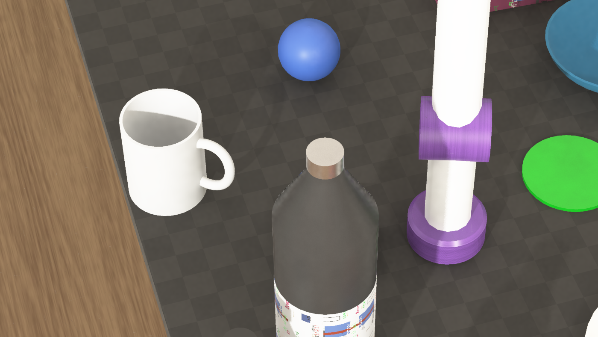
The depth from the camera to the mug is 5.3 feet.
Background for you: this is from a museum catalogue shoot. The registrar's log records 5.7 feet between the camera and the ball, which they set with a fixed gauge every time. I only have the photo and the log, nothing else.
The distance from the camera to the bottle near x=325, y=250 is 4.4 feet.
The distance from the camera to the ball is 5.7 feet.
